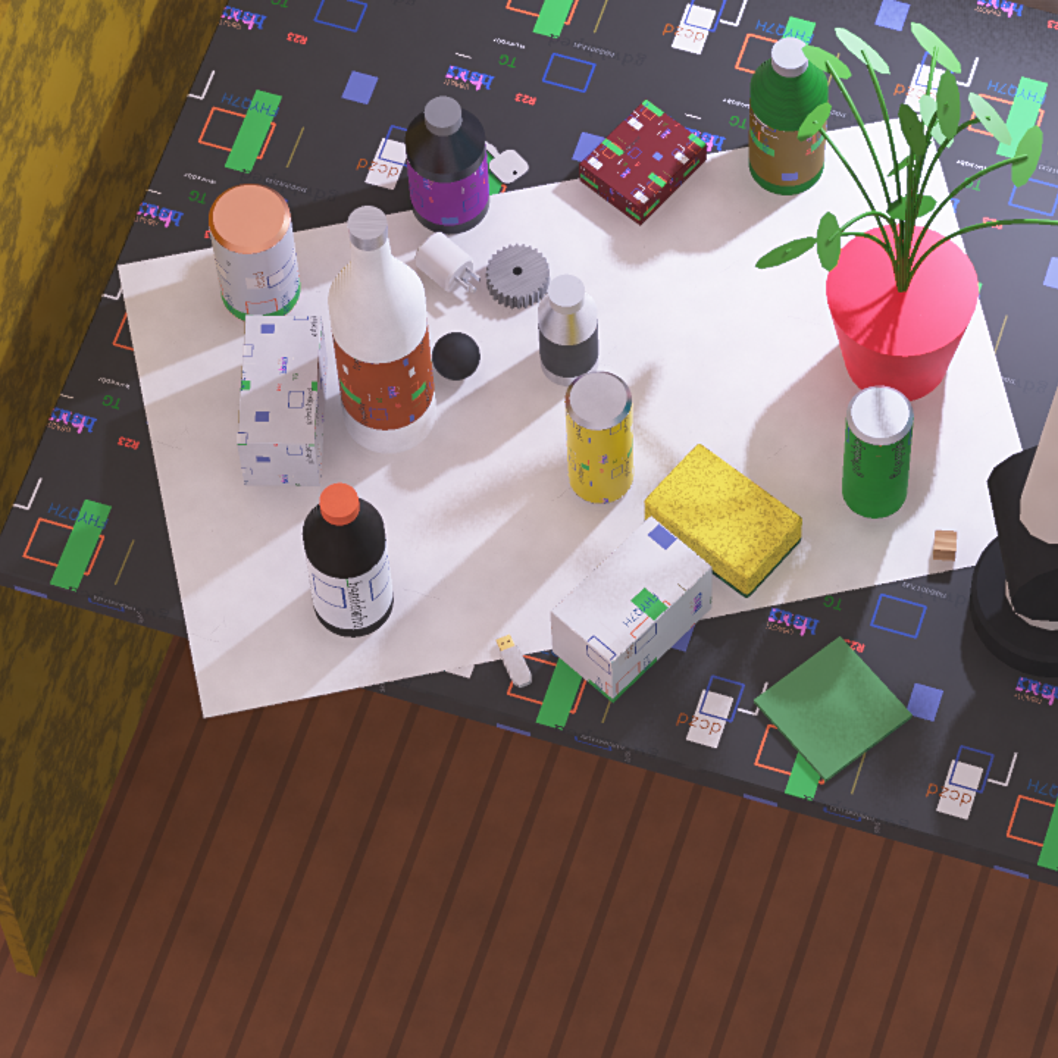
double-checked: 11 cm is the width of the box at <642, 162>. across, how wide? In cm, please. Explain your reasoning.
Physical size ~ 11.0 cm (your figure)
So the width is 11.0 cm.
